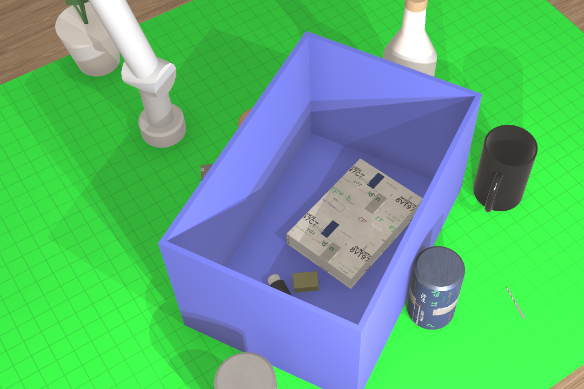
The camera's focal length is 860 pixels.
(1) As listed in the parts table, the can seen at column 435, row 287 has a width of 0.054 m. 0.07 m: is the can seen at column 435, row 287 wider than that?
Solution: No
